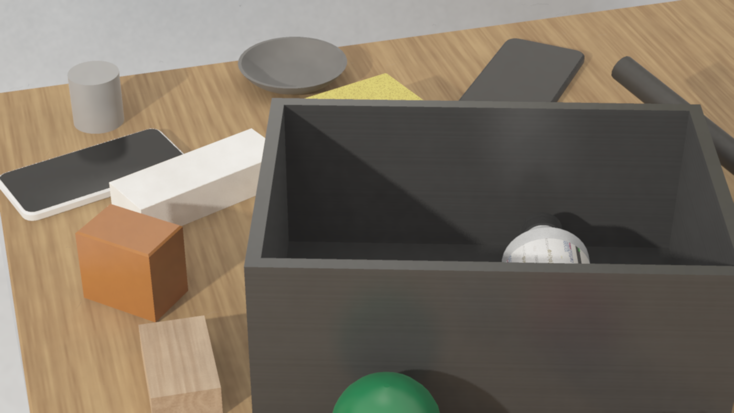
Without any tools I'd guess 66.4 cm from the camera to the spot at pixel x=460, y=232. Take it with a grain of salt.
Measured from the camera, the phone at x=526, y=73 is 126.1 cm away.
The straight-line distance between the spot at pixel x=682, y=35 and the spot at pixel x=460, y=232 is 41.3 cm.
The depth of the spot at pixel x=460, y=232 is 104.8 cm.
